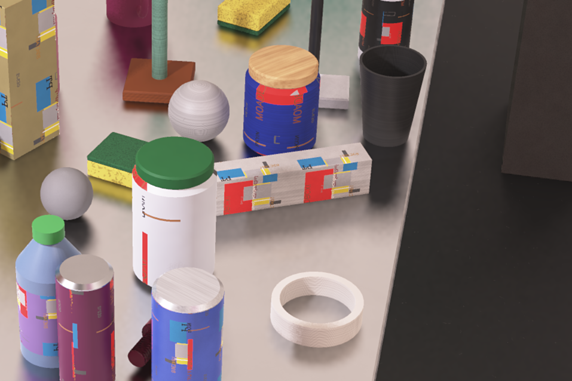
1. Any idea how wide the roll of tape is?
9 centimetres
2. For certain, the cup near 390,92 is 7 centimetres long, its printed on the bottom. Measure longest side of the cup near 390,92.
7 centimetres
